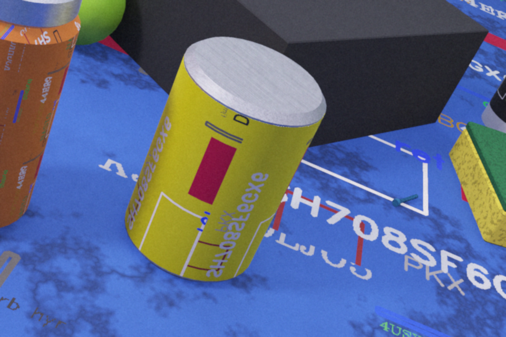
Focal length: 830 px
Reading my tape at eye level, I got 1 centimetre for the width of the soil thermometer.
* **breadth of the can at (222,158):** 7.1 centimetres
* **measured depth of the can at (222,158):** 38.6 centimetres
